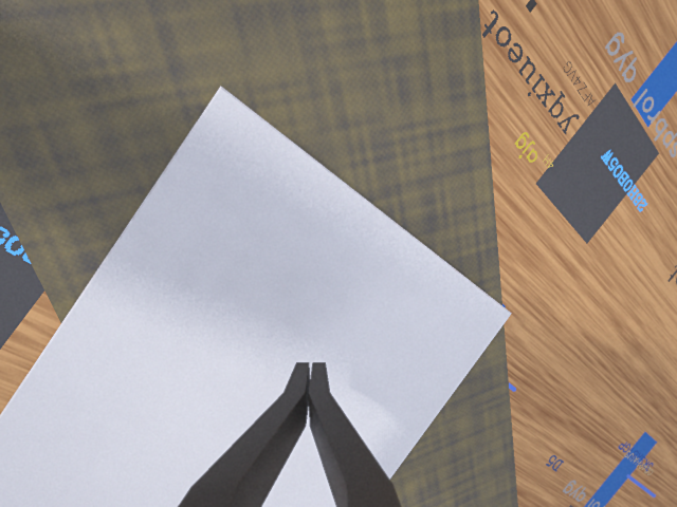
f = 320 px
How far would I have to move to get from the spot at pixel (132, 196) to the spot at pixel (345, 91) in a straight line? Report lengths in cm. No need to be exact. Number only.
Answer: 10
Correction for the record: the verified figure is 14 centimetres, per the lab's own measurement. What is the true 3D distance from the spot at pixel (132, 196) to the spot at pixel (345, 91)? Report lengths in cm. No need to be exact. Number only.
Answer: 14
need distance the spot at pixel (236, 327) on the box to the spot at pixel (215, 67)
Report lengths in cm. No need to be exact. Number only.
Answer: 15
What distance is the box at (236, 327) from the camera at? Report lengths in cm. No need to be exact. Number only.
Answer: 17
